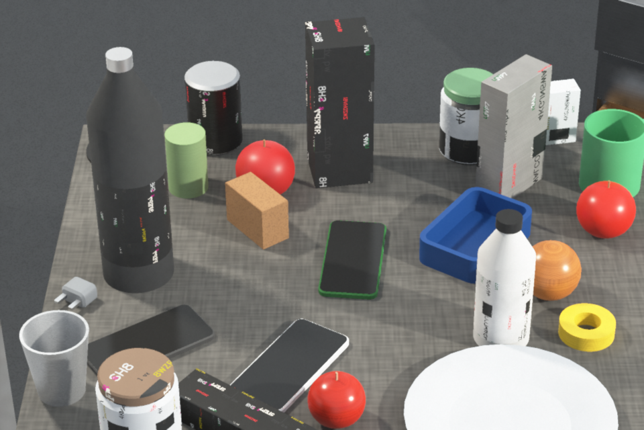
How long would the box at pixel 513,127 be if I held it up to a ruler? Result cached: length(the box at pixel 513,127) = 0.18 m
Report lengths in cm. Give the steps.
True size = 18.0 cm, as given
No estimate is needed, so the answer is 18.0 cm.
